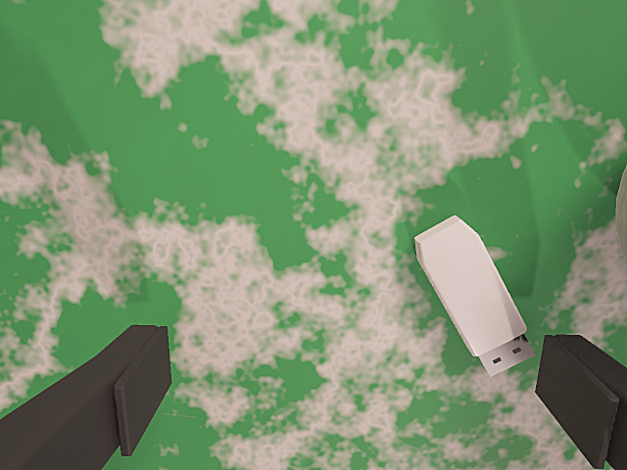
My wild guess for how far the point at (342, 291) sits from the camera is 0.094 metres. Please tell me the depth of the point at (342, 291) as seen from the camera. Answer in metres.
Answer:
0.127 metres
